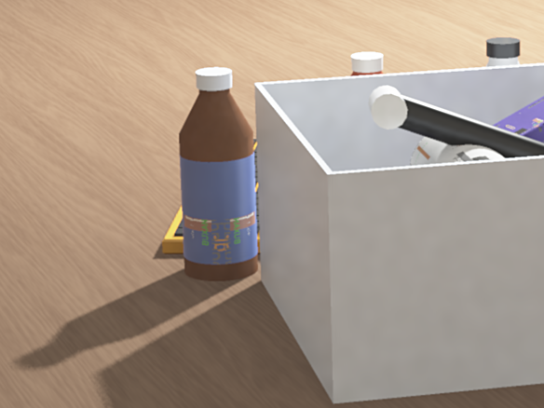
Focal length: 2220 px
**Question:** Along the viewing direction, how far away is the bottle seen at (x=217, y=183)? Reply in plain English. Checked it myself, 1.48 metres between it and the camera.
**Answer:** It's 1.48 metres away.

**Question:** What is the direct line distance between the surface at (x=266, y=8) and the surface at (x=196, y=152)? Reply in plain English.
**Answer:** I get 0.98 metres.

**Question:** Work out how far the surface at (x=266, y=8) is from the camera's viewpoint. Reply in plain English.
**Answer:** Depth: 2.44 metres.

